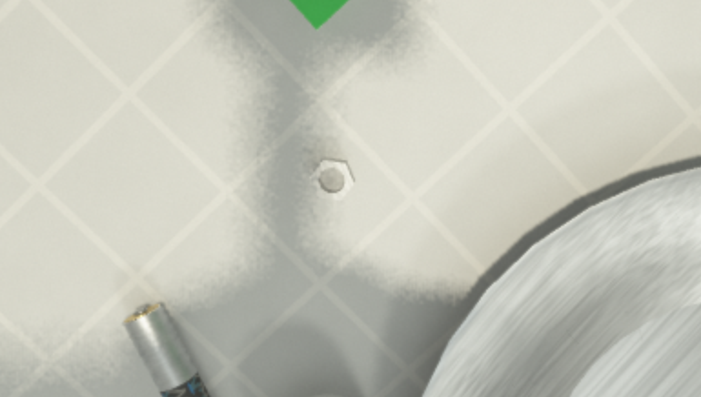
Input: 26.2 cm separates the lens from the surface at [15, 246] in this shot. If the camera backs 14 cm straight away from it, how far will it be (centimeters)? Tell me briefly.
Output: Going by the figure you gave, it's 40.2 cm.
